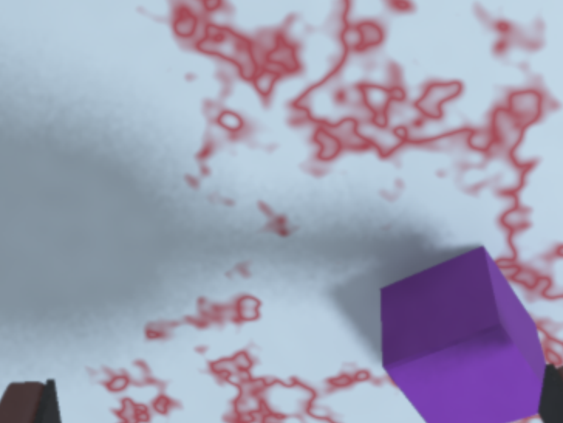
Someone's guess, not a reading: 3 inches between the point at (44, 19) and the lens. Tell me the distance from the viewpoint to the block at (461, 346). The camera is 6.6 inches from the block at (461, 346).
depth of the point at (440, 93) Maybe 6.5 inches.
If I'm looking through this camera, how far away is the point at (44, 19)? Around 6.5 inches.
